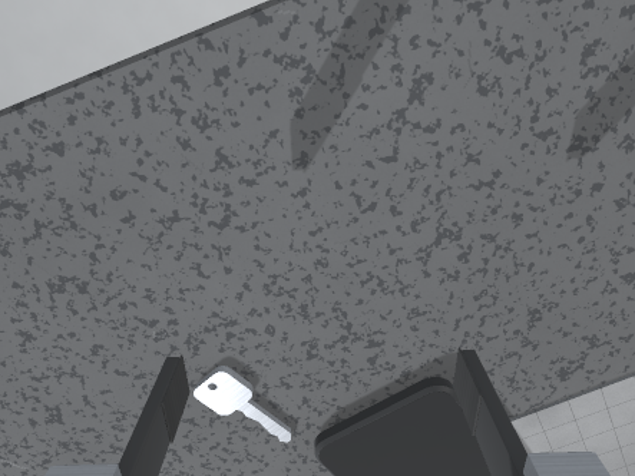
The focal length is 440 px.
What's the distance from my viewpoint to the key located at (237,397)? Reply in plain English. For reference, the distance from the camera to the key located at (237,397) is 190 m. 190 m can't be right. It looks like about 190 millimetres.
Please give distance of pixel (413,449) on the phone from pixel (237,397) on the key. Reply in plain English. About 83 millimetres apart.
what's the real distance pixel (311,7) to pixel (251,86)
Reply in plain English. Estimated: 29 millimetres.
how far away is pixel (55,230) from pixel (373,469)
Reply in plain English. Looks like 170 millimetres.
